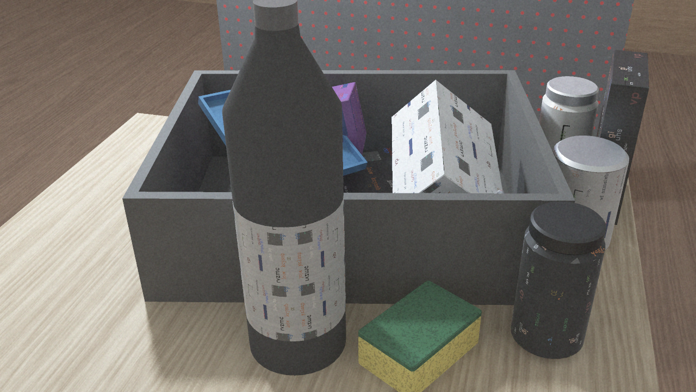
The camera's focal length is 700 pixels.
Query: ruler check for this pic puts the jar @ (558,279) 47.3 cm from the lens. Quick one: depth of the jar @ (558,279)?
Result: 47.3 cm
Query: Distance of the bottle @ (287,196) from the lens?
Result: ~42.5 cm
